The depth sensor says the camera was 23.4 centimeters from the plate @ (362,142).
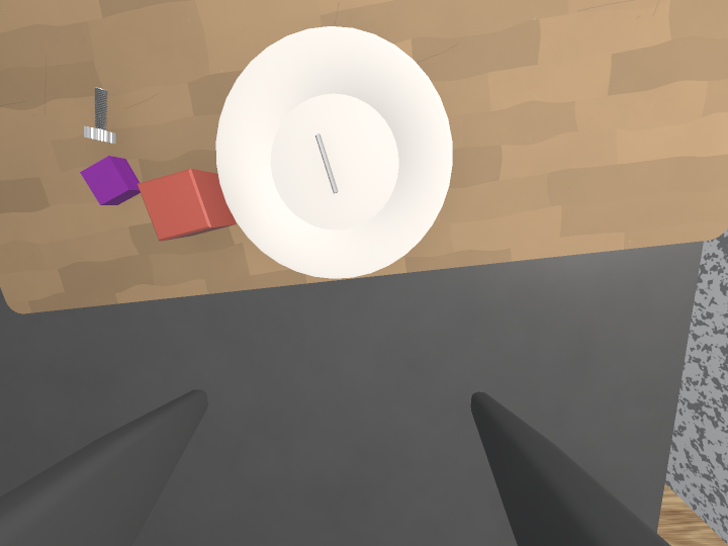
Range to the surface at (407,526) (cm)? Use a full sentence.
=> The distance between the lens and the surface at (407,526) is 31.8 centimeters.
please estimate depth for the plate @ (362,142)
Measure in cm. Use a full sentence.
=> The plate @ (362,142) sits 23.4 centimeters from the camera.
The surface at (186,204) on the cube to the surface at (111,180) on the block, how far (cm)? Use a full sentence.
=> A string stretched from the surface at (186,204) on the cube to the surface at (111,180) on the block would measure 8.1 centimeters.
